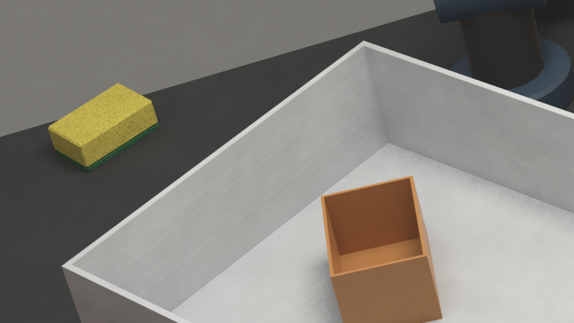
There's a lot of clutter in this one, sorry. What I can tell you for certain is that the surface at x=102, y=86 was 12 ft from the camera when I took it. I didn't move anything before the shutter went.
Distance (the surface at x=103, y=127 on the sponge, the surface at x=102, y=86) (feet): 4.8
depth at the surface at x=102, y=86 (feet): 12
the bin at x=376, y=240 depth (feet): 6.6
